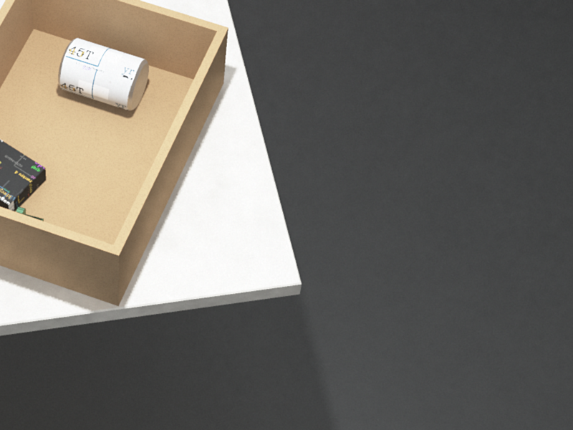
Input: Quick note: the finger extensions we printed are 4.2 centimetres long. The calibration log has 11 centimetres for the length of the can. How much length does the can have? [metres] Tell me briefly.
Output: You said it's 0.11 m.
